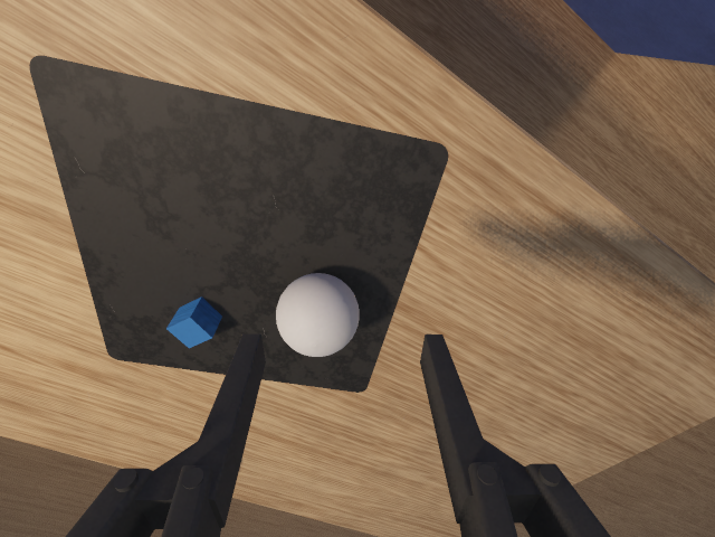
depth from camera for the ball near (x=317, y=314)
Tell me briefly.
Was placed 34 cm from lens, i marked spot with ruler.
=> The ball near (x=317, y=314) has a depth from the camera of 34 cm.
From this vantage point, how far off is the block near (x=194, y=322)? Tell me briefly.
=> The camera sees the block near (x=194, y=322) at a depth of 40.2 cm.
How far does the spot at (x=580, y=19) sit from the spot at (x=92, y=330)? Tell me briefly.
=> Going straight from the spot at (x=92, y=330) to the spot at (x=580, y=19) covers 151.2 cm.
